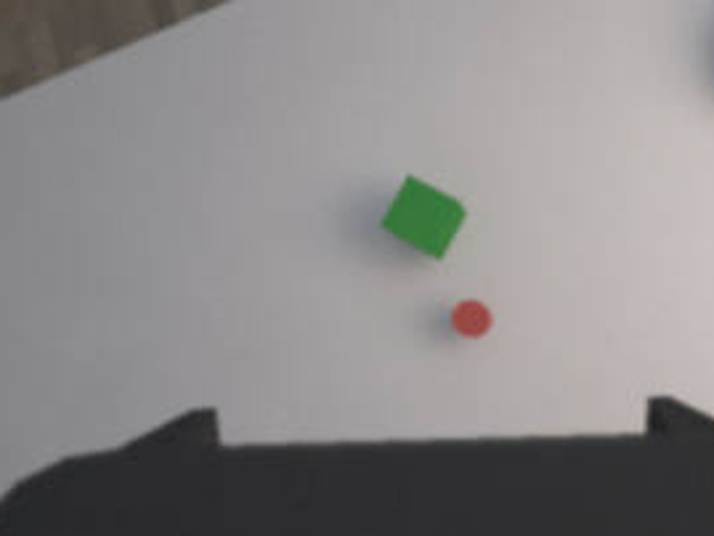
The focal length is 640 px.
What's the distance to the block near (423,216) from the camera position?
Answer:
approx. 42 centimetres
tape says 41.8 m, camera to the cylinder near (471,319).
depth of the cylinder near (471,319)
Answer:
It looks closer to 41.8 centimetres, so I'd double-check that 41.8 m.
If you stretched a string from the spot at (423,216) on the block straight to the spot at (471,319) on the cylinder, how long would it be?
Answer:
approx. 7.6 centimetres
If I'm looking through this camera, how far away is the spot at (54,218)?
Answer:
approx. 56 centimetres
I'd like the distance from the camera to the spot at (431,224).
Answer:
approx. 41.7 centimetres
